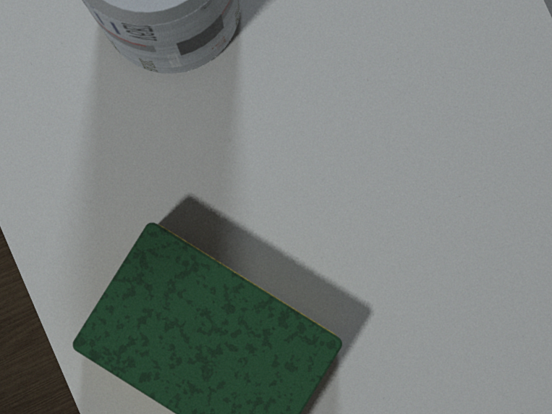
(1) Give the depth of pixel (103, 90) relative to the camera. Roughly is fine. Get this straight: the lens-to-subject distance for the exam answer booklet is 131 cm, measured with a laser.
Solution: 58 cm.
